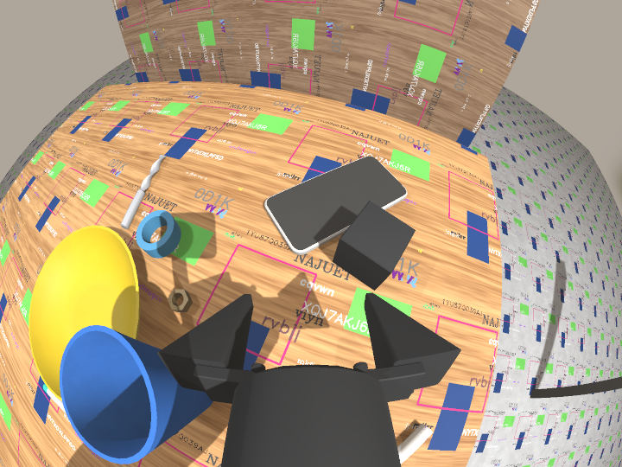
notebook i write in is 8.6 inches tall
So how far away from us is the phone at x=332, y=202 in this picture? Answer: 9.8 inches
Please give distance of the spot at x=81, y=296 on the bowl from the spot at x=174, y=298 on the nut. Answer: 5.3 inches
